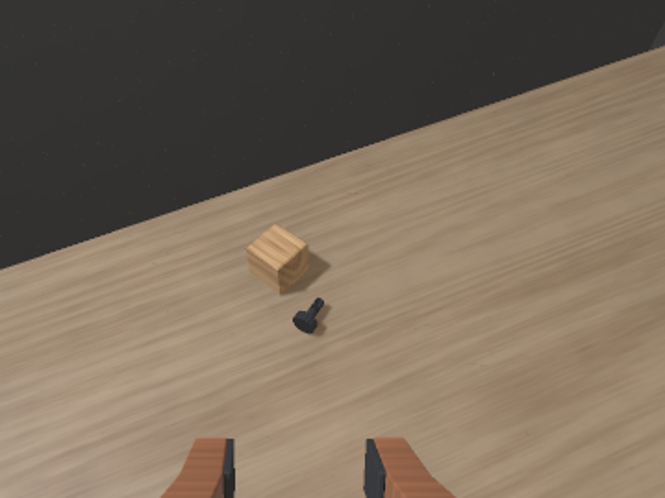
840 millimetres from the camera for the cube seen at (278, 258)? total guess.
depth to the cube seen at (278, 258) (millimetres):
417
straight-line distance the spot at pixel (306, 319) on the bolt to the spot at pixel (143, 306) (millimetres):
142
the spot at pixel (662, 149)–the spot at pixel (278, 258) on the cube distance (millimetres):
391
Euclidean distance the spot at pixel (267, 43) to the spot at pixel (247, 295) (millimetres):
509
